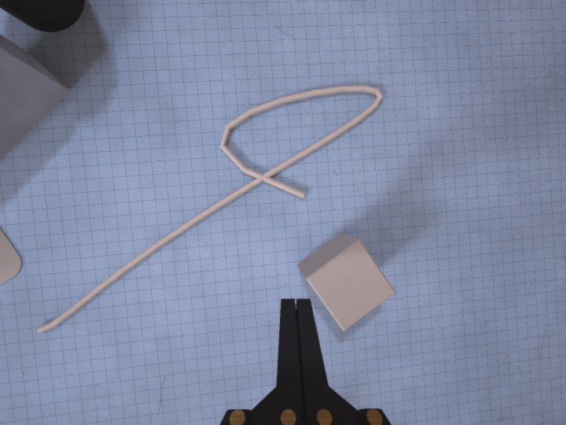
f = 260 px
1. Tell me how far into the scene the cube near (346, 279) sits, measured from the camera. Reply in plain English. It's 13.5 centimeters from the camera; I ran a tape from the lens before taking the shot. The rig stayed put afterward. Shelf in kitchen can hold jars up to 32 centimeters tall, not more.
13.5 centimeters from the camera.
